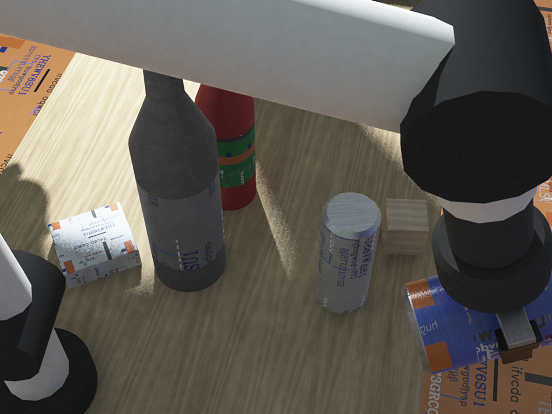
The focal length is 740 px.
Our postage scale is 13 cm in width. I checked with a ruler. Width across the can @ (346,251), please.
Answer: 5.1 cm
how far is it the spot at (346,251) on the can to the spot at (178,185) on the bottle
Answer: Estimated: 15.9 cm.
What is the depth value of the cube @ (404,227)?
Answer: Looks like 76.4 cm.
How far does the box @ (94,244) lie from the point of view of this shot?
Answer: Maybe 76.7 cm.
